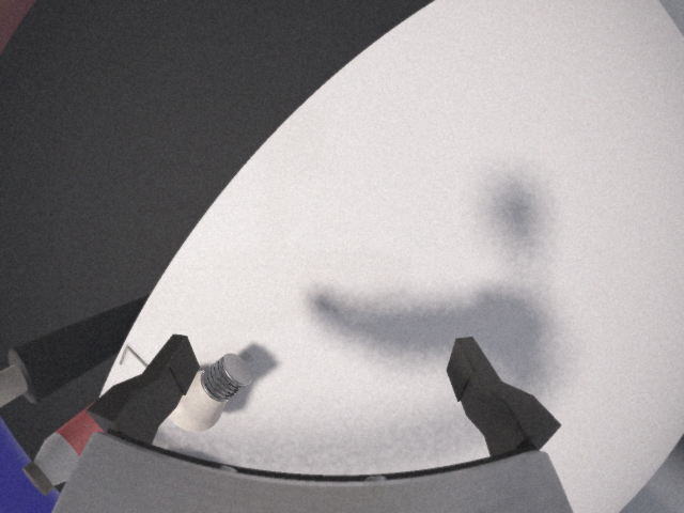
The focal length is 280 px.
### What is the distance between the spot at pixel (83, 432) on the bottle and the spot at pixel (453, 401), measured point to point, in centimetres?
Around 33.2 centimeters, point to point.

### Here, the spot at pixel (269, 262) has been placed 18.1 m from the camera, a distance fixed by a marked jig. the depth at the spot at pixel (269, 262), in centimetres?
It looks closer to 18.1 centimeters, so I'd double-check that 18.1 m.

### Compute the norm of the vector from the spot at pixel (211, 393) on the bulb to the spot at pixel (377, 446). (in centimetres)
My estimate is 14.1 centimeters.

